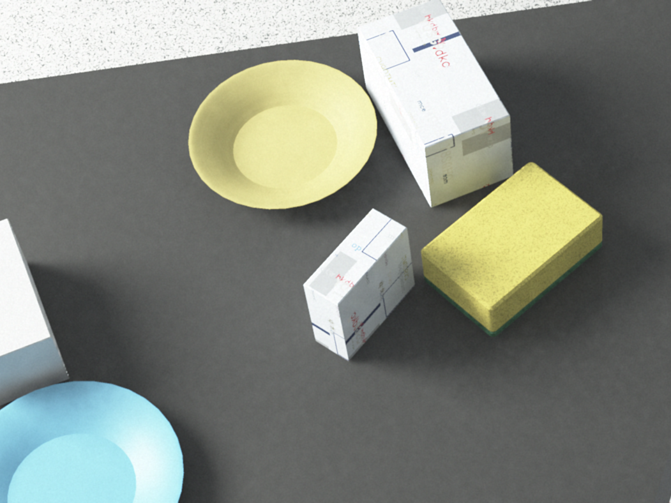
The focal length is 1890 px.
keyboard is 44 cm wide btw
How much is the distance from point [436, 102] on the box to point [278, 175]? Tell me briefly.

~14 cm

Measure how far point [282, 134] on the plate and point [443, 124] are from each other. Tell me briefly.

Around 16 cm.

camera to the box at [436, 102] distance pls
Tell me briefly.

139 cm from the camera.

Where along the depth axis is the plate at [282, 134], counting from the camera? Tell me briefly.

Around 148 cm.

